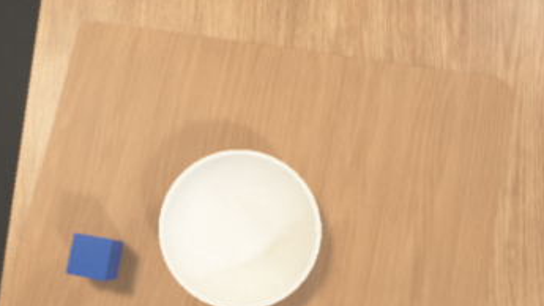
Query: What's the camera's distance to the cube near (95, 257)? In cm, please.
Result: Depth: 28.1 centimeters.
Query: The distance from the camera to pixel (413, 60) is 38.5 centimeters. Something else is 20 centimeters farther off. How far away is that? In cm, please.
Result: Going by the figure you gave, it's 58.5 centimeters.
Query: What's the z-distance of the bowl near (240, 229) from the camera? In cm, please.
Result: 32.7 centimeters from the camera.
